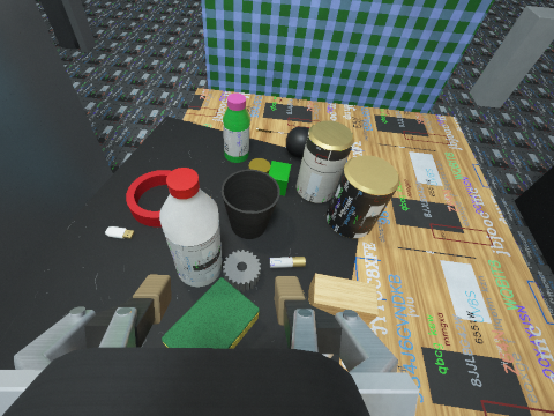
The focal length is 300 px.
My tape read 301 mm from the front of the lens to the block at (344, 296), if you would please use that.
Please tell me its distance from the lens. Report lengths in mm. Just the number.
301
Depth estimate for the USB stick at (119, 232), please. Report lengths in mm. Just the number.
345
